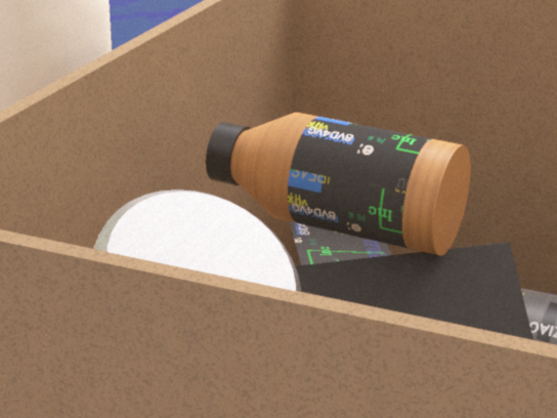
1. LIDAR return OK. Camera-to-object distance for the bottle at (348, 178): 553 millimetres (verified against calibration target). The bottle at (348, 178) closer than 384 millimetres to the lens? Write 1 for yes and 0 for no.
0
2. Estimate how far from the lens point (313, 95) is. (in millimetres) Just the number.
723
